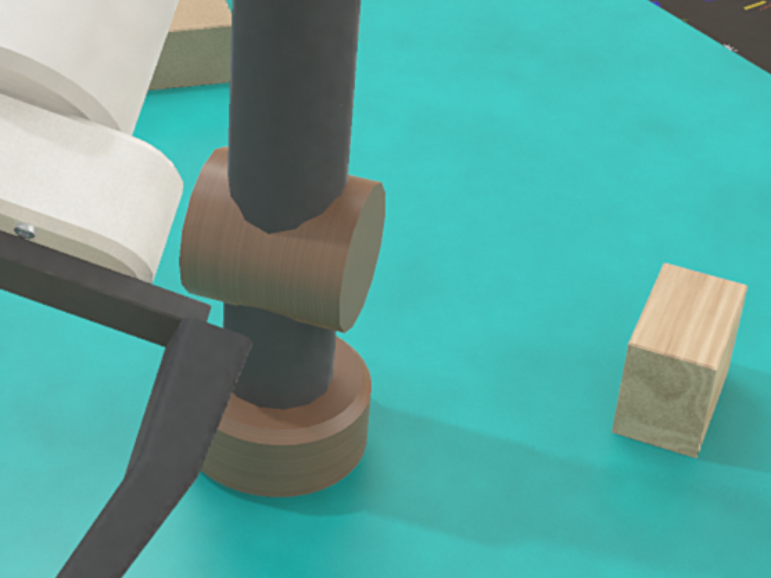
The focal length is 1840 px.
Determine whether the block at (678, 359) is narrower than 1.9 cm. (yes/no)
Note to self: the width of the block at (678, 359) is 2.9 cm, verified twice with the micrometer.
no
